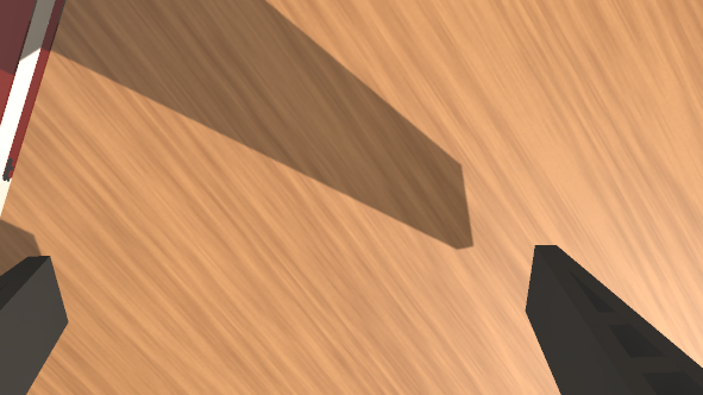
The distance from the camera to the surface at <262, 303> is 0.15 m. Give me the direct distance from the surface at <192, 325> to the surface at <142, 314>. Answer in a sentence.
I get 0.012 m.
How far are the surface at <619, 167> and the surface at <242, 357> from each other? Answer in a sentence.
It comes to 0.11 m.
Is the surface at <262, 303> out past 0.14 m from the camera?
Yes
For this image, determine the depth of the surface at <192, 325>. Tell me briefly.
0.149 m.
